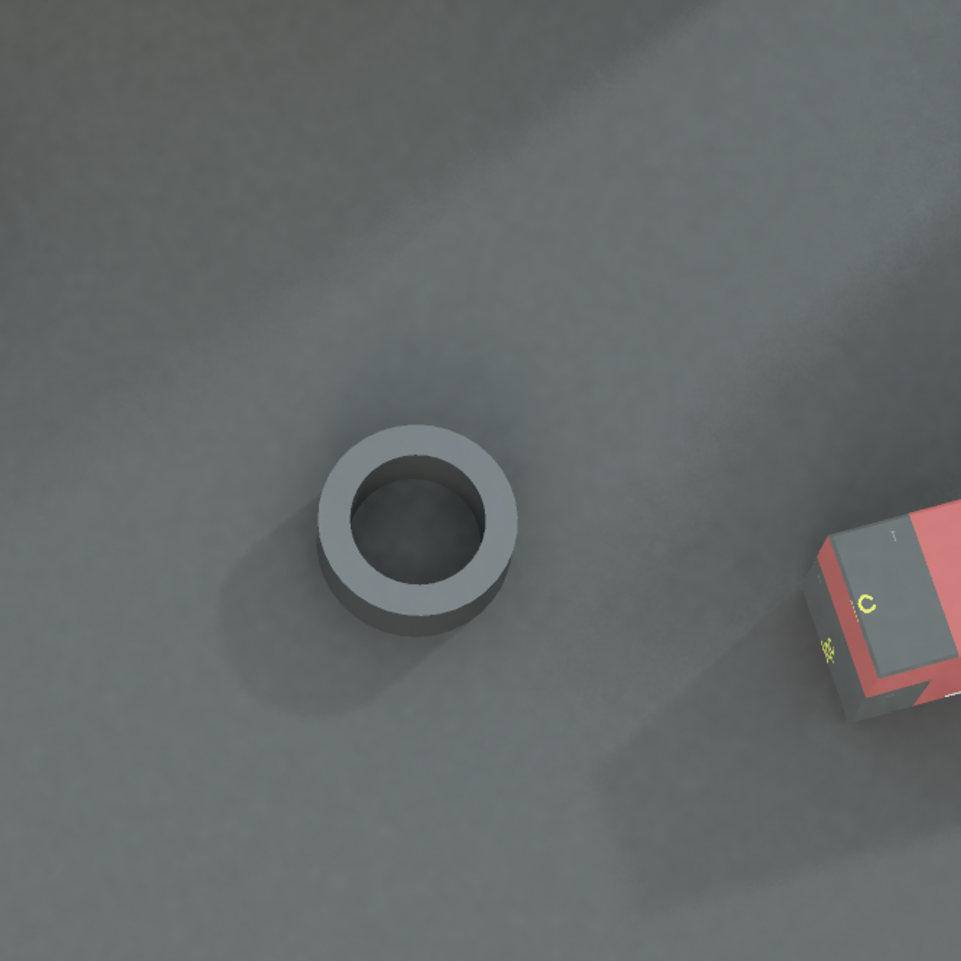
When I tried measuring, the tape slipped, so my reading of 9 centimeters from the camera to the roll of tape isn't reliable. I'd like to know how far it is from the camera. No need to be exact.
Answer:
85 centimeters.
